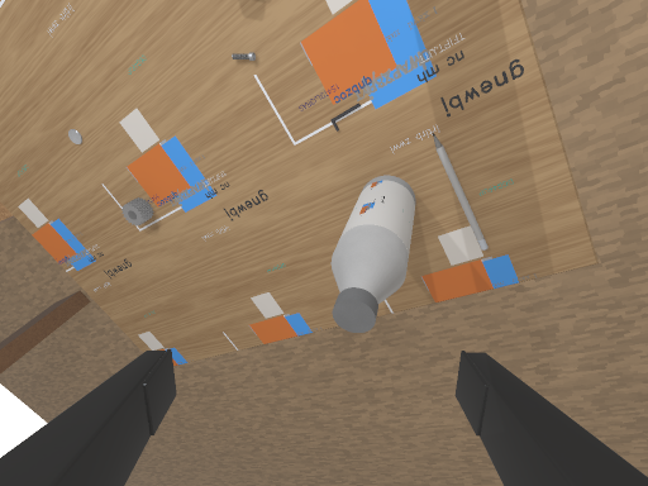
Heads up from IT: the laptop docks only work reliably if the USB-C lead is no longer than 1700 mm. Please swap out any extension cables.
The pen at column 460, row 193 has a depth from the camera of 365 mm.
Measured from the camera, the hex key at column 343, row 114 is 360 mm away.
